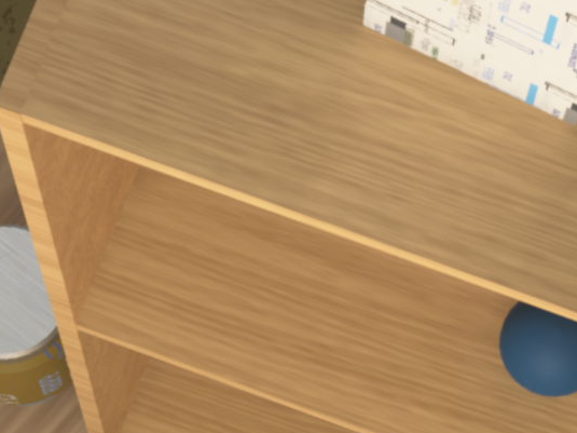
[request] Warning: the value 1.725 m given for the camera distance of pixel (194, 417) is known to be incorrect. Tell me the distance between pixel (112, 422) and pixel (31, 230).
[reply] 0.368 m
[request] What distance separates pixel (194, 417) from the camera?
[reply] 1.441 m
